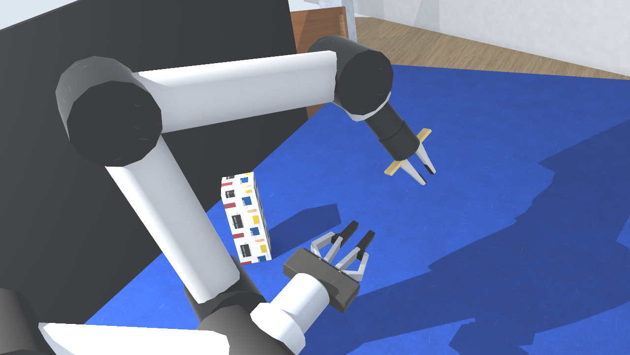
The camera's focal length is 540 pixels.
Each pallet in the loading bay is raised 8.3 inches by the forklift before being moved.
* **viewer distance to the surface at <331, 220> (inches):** 49.4
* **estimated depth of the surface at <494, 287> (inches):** 39.7
